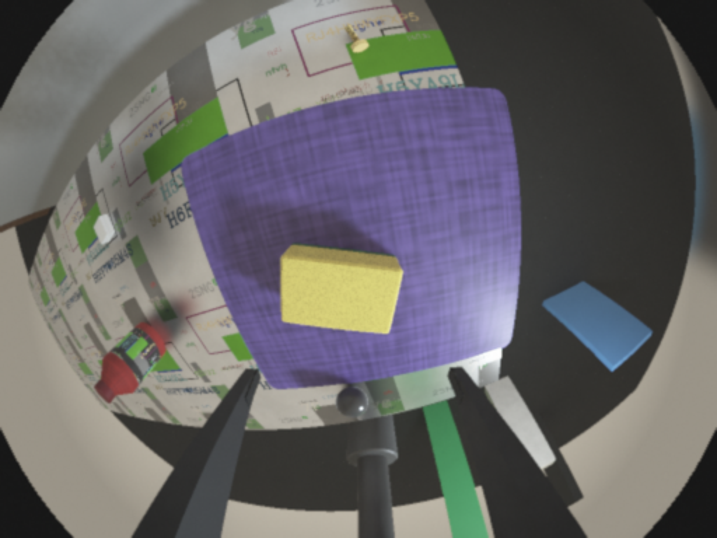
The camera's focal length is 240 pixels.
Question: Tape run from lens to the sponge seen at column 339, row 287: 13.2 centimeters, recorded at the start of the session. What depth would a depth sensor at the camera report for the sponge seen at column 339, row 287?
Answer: The range from the camera to the sponge seen at column 339, row 287 is 13.2 centimeters.

